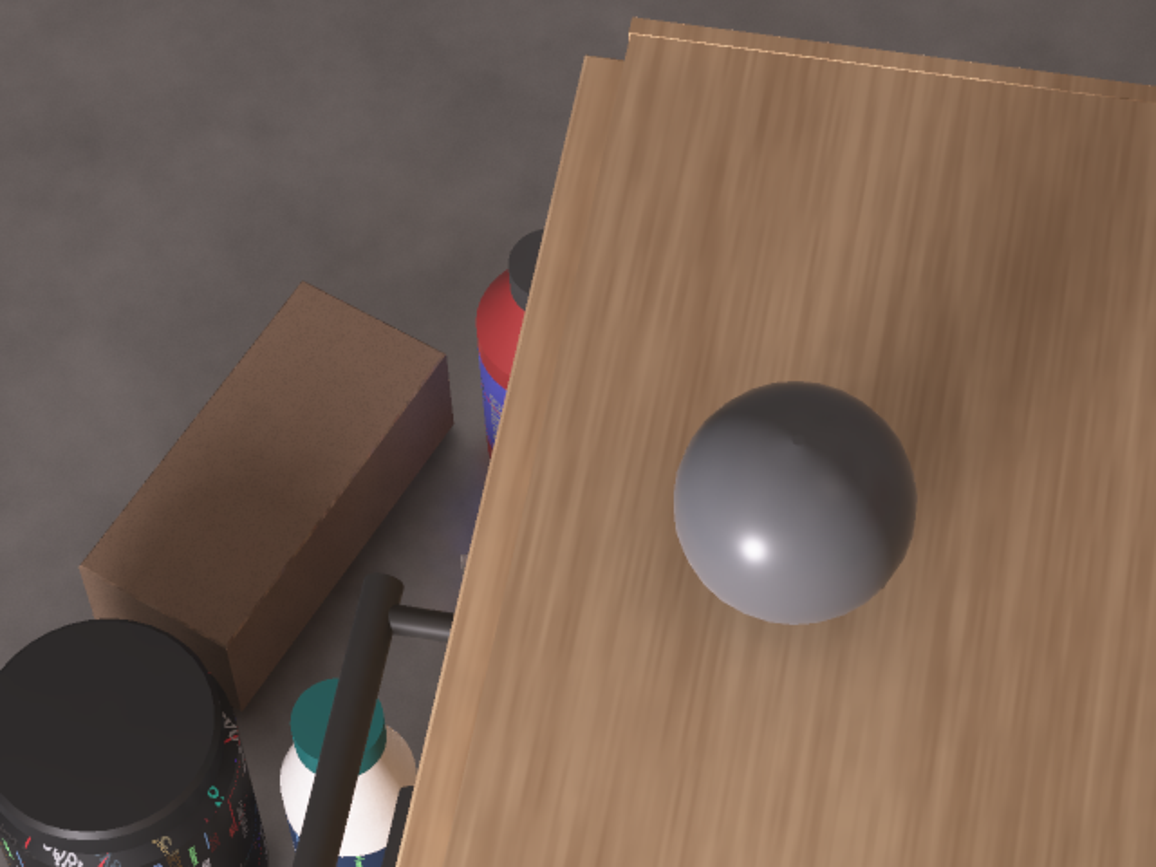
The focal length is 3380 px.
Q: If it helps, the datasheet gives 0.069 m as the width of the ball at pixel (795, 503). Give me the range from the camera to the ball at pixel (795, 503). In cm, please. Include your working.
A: Physical size ≈ 6.9 cm (your figure)
Edge pixels: (674, 503), (916, 503)
Apparent size = 916 - 674 = 242 px
Depth = focal length * physical size / apparent size = 3380 * 6.9 / 242 = 96.4 cm
